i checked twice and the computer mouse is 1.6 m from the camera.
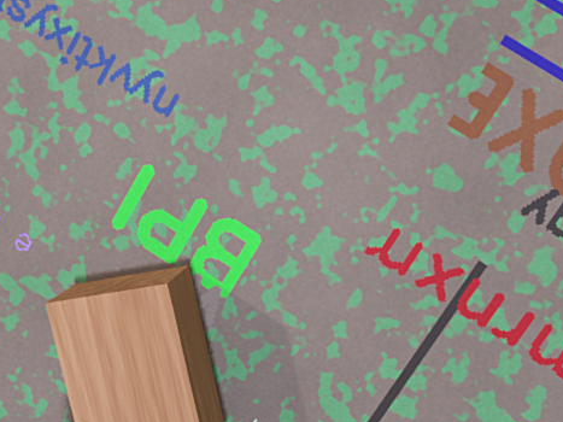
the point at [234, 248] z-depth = 0.164 m
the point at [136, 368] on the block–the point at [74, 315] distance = 0.014 m
